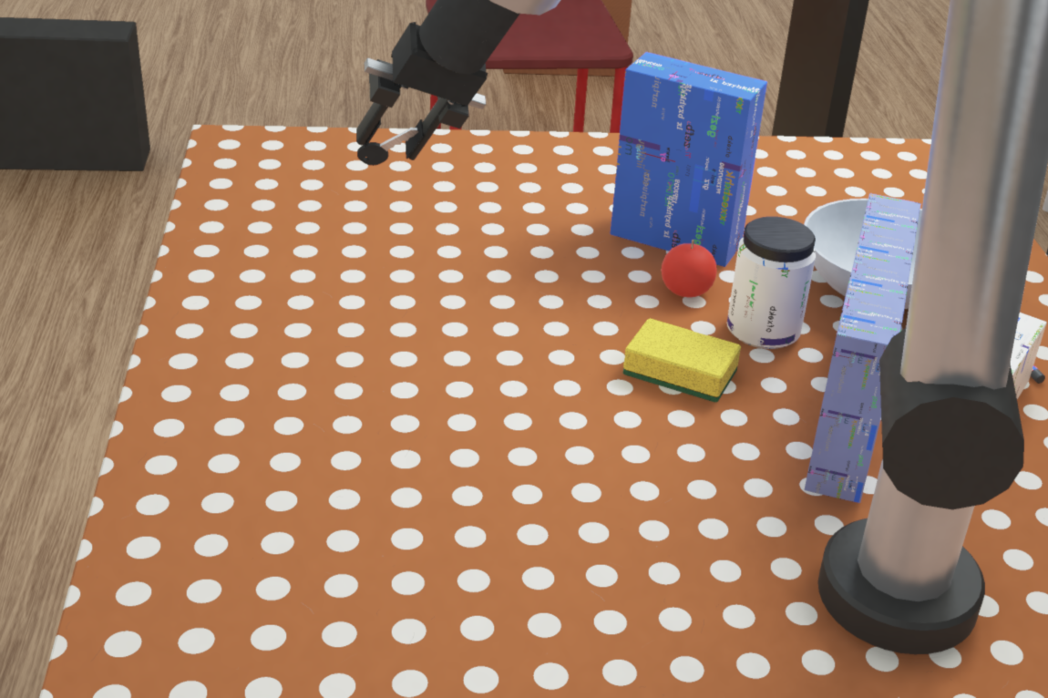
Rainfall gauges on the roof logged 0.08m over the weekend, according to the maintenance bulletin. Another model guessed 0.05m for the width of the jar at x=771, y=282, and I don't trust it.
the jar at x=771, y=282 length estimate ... 0.14m
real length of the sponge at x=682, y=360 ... 0.11m
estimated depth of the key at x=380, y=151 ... 0.97m
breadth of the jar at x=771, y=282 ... 0.08m
